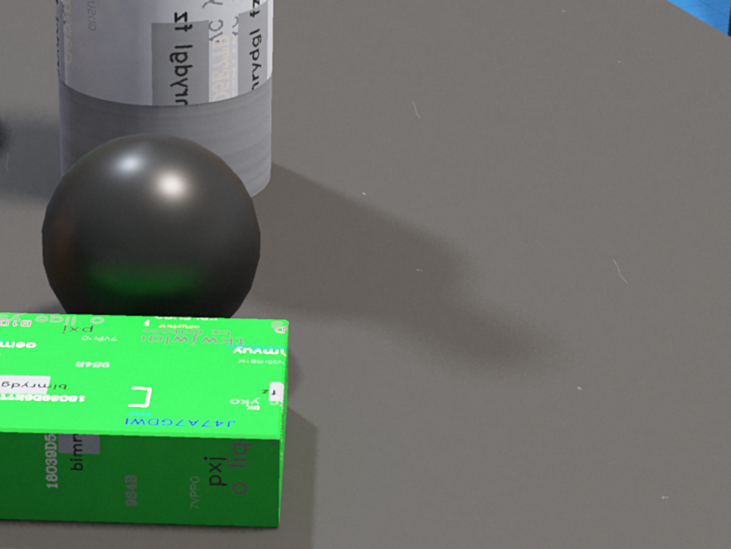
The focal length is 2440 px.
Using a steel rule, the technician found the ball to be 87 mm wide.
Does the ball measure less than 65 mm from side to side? No.
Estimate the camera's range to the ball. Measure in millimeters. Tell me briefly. The ball has a depth from the camera of 958 mm.
